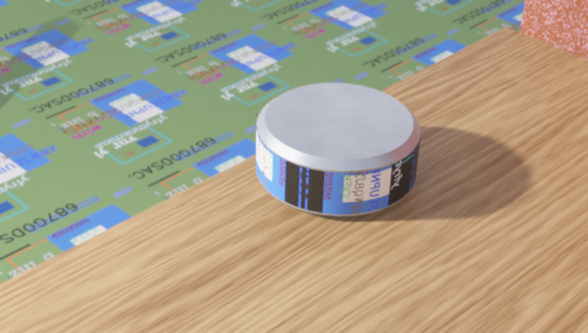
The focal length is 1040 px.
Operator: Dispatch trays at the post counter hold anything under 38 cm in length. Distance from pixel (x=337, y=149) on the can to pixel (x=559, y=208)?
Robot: 12.2 cm.
